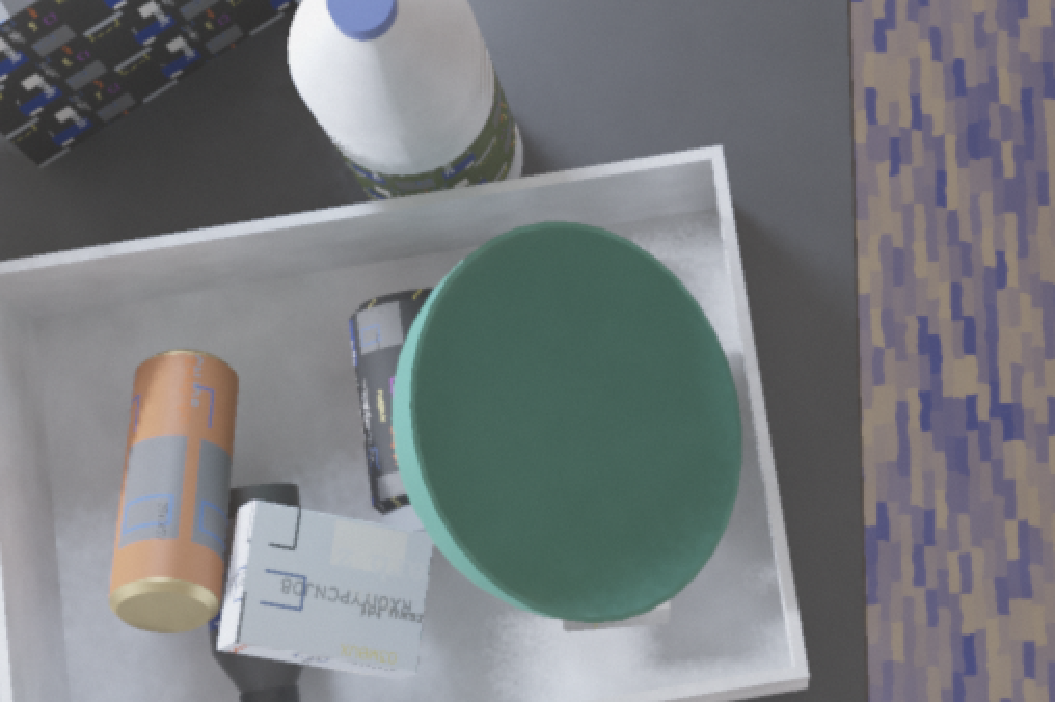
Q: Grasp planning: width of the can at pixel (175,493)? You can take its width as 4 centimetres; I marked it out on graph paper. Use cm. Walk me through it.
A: Actual size ≈ 4.0 cm (from the question)
There's nothing to calculate: the width is 4.0 cm.
